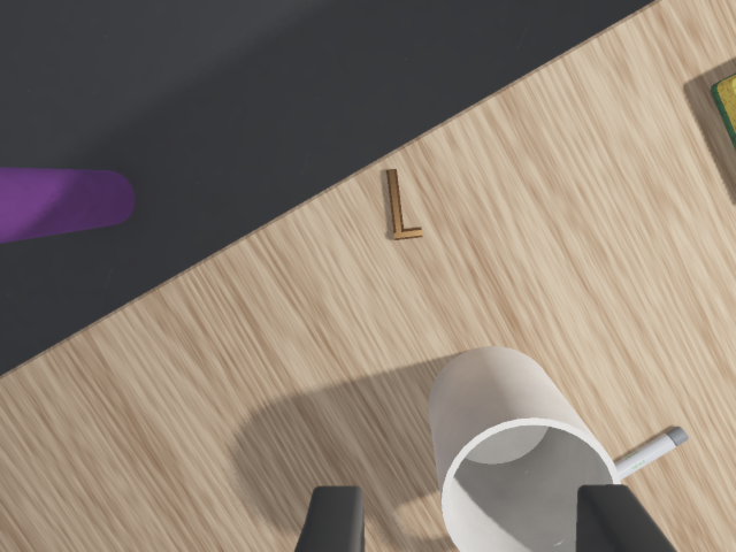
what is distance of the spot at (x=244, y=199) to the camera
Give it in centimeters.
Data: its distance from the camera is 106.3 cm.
106.3 cm
